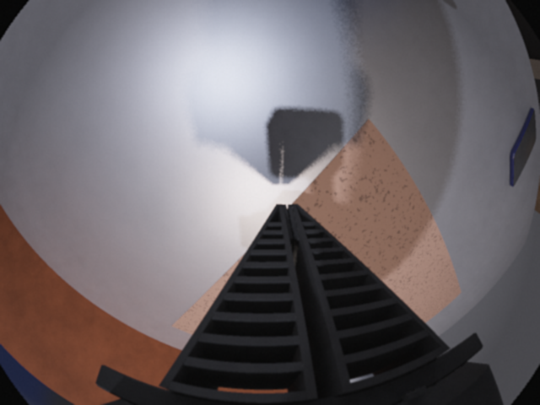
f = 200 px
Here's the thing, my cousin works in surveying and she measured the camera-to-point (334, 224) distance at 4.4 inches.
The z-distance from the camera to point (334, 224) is 4.4 inches.
